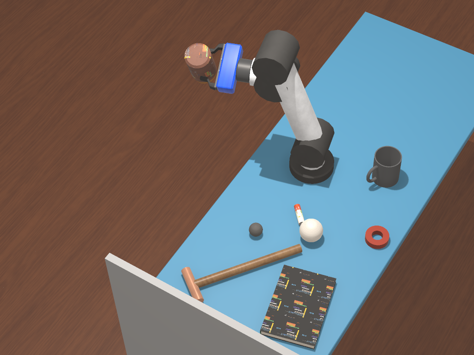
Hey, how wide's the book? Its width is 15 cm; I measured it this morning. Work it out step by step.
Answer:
True span = 15.0 cm (your figure)
So the width is 15.0 cm.
